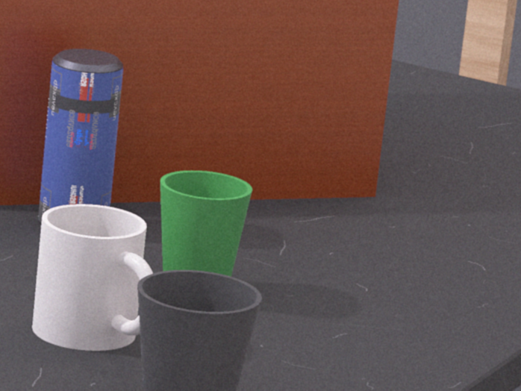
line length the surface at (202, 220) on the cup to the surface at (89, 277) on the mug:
13 centimetres
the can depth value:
224 centimetres
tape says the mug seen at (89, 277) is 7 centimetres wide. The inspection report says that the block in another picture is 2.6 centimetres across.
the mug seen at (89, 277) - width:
7 centimetres
